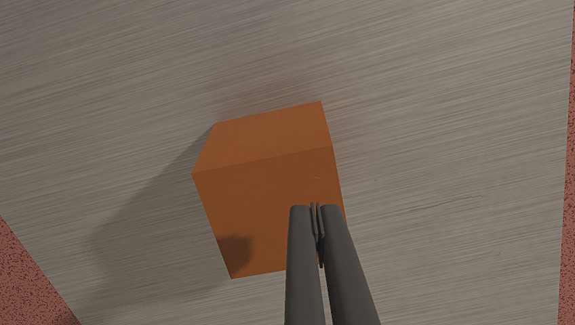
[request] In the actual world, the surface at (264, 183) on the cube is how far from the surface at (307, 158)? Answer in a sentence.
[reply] The 3D distance between the surface at (264, 183) on the cube and the surface at (307, 158) comes to 18 millimeters.
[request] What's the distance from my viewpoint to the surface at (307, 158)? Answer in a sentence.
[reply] The surface at (307, 158) is at a depth of 133 millimeters.
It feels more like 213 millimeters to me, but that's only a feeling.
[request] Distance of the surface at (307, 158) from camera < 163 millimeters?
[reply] Yes
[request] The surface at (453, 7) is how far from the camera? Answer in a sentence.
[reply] Seen from the camera, the surface at (453, 7) lies at a depth of 159 millimeters.
